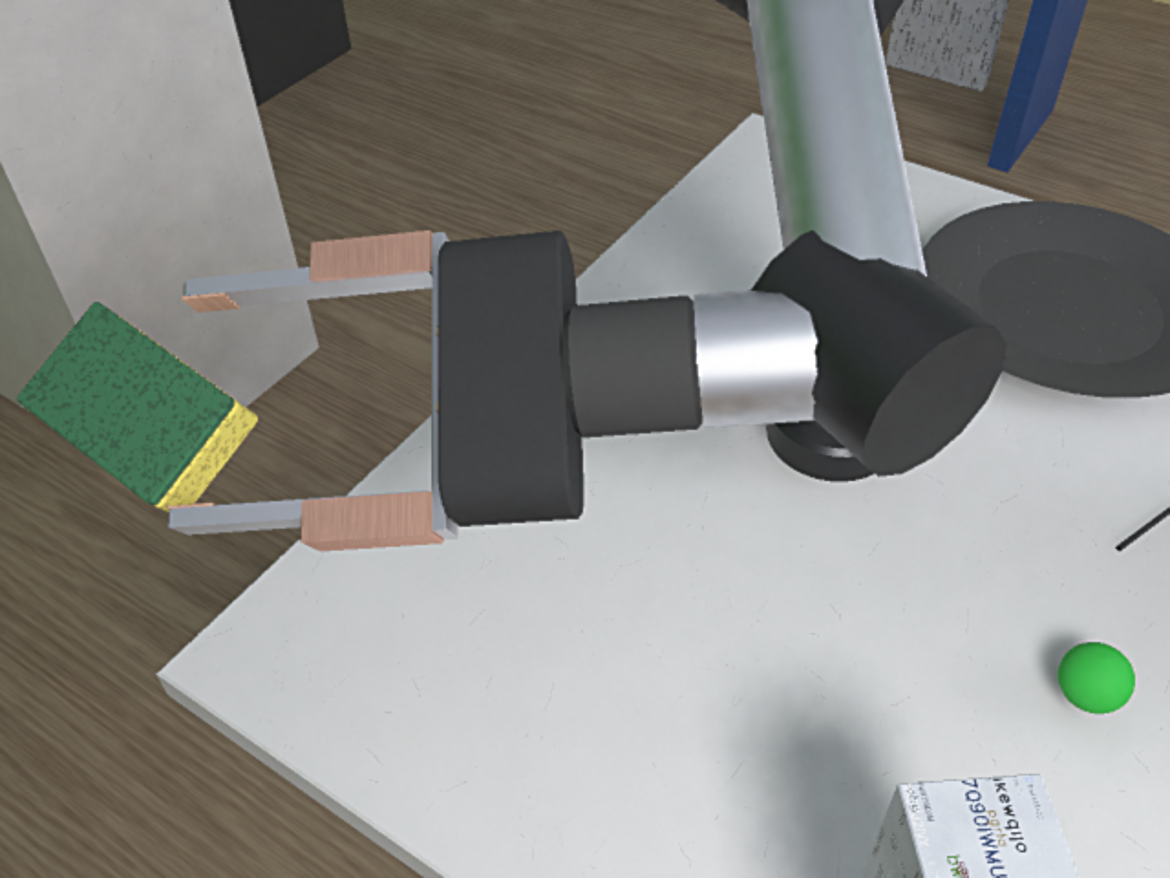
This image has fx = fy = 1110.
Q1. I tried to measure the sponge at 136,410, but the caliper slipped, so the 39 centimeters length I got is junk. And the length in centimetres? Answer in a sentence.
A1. The true length of the sponge at 136,410, not its pixel size, is 9.2 centimetres.

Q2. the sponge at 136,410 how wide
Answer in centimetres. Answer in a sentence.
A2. In reality, the sponge at 136,410 is 5.7 centimetres wide.

